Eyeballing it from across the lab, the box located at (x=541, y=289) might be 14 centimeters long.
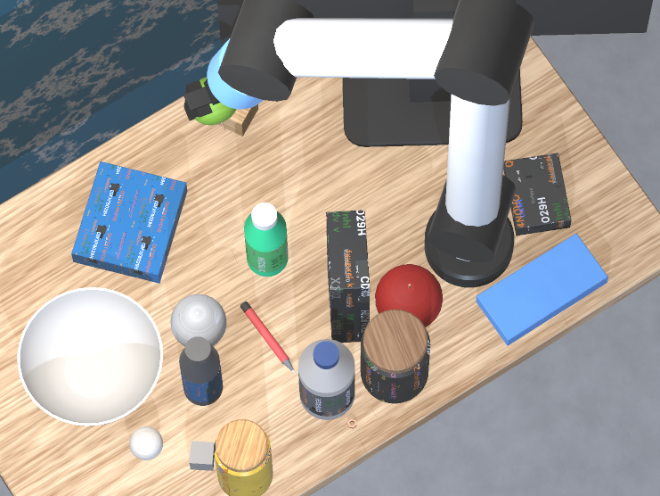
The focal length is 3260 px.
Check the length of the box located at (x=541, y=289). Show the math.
Distance from the camera ≈ 391.3 cm
Opposite edges: (490, 321), (592, 257)
Size in pixels = sqrt((592 - 490)^2 + (321 - 257)^2) = 120 px
Actual size = distance from the camera * size in pixels / focal length = 391.3 * 120 / 3260 = 14.4 cm
